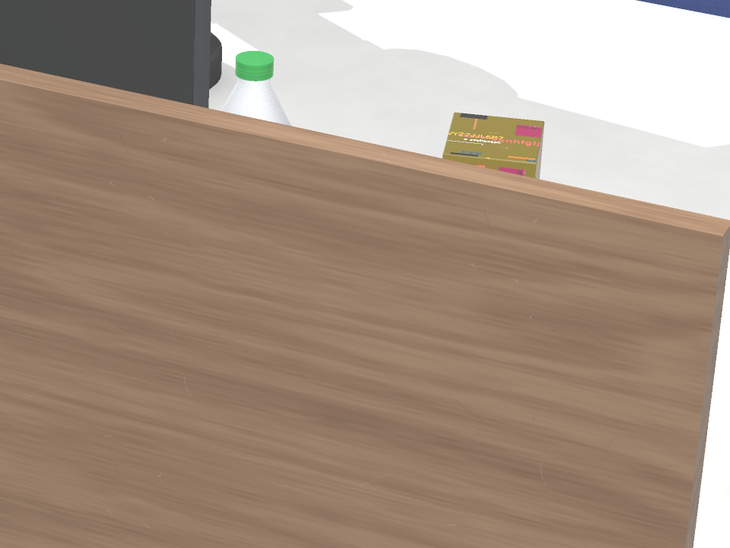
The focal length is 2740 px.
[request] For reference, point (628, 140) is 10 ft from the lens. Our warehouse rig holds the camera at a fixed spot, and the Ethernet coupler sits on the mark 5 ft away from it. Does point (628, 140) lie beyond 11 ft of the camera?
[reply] no
